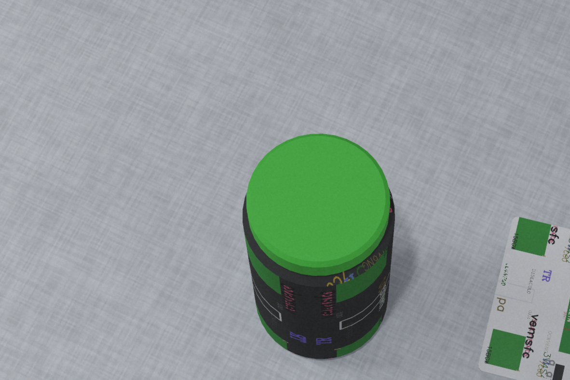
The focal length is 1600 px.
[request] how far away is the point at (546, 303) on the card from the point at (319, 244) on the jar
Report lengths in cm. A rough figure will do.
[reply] 18 cm
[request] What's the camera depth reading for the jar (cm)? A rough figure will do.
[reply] 68 cm
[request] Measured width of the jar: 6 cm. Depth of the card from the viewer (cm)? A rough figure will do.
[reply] 77 cm
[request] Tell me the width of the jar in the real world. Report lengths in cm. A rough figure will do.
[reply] 6 cm
